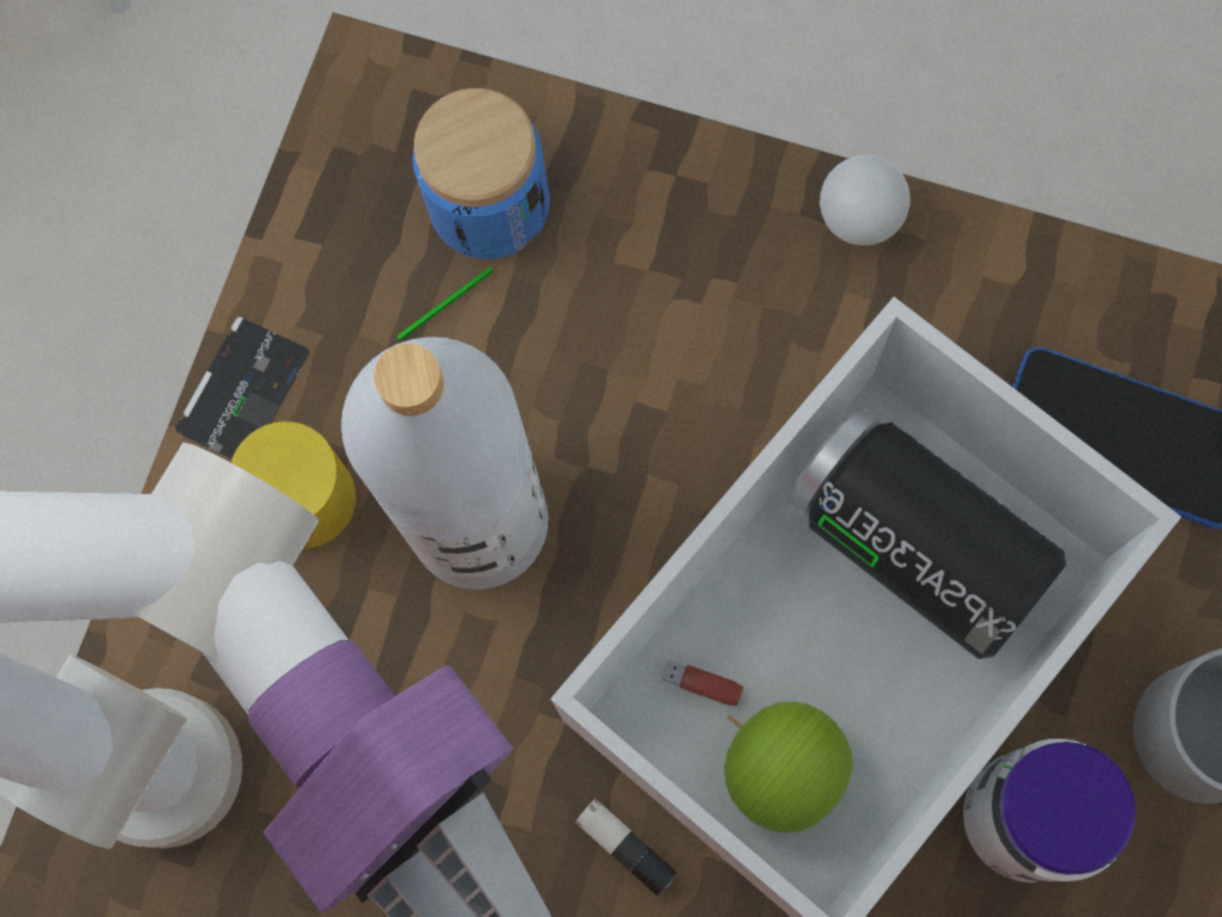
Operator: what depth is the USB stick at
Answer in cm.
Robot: The camera is 103.6 centimetres from the USB stick.
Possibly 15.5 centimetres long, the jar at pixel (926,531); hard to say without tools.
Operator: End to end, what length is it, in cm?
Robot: around 14.5 centimetres
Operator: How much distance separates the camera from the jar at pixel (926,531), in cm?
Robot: It's 94.7 centimetres away.
